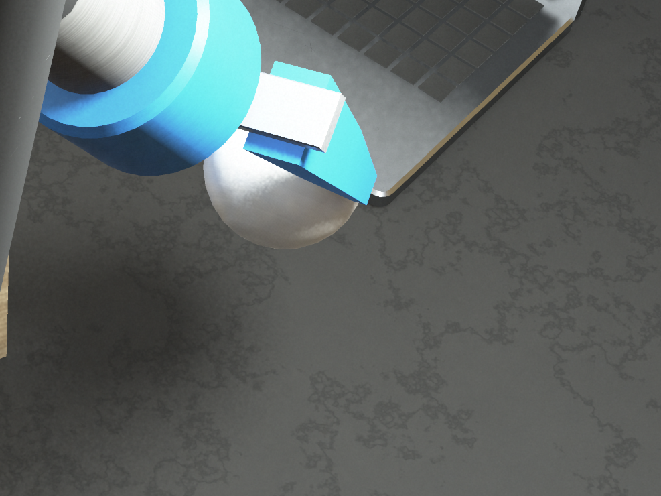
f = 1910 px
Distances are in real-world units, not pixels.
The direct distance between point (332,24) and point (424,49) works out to 5.5 centimeters.
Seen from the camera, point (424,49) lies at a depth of 109.4 centimeters.
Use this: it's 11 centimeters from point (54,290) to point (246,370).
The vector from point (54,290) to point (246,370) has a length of 11 centimeters.
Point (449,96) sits 111.6 centimeters from the camera.
